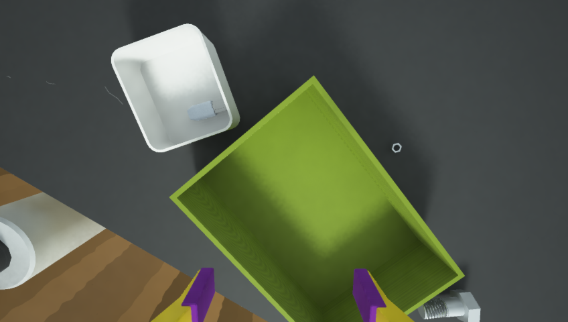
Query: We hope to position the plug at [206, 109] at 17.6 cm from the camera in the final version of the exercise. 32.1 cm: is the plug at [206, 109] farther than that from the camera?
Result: no
